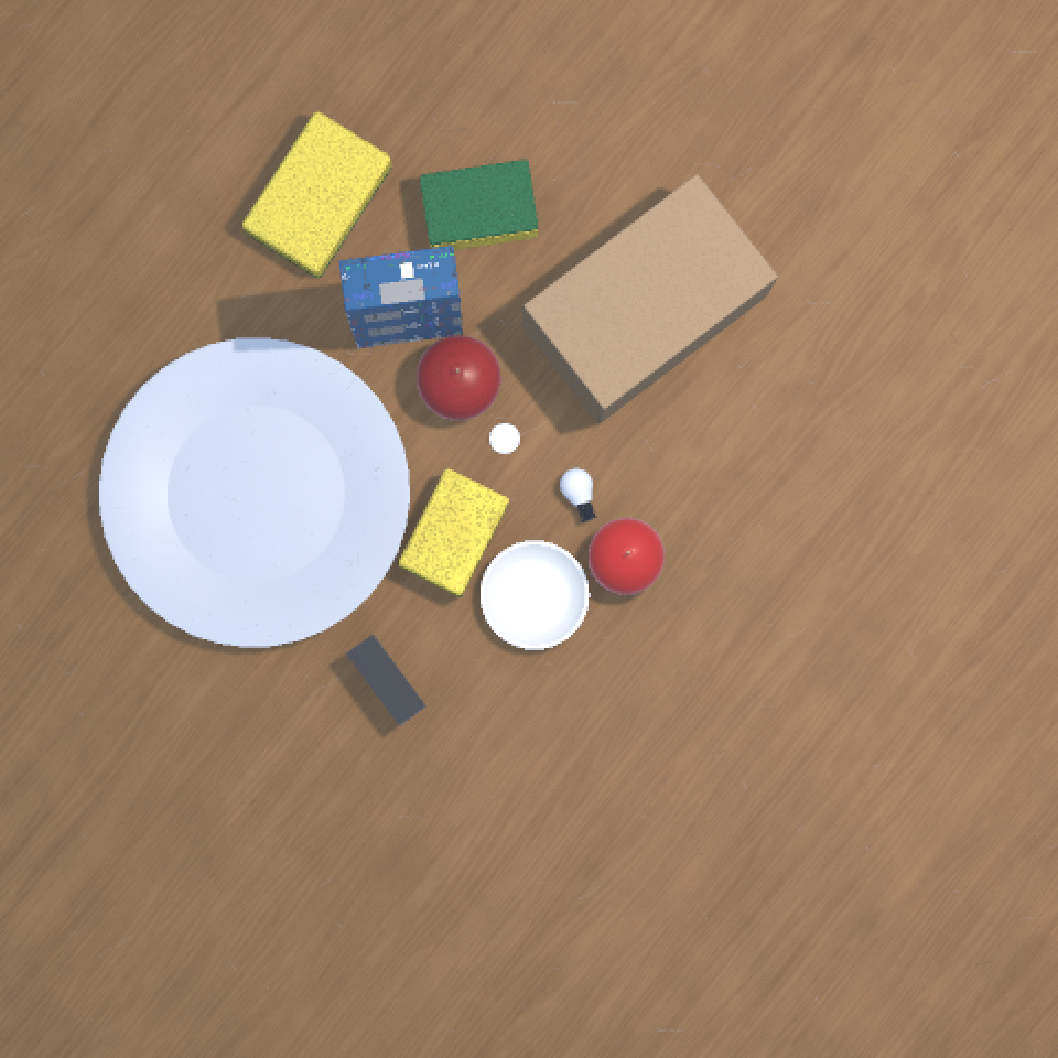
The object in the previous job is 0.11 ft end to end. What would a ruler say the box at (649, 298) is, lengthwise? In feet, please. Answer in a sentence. The true length of the box at (649, 298), not its pixel size, is 0.6 ft.
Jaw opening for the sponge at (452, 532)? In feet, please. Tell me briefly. Width-wise, the sponge at (452, 532) comes in at 0.2 ft.
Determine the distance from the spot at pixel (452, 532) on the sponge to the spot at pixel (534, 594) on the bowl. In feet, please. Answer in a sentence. The straight-line distance between the spot at pixel (452, 532) on the sponge and the spot at pixel (534, 594) on the bowl is 0.3 ft.
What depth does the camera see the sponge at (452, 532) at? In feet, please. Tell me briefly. The depth of the sponge at (452, 532) is 6.8 ft.
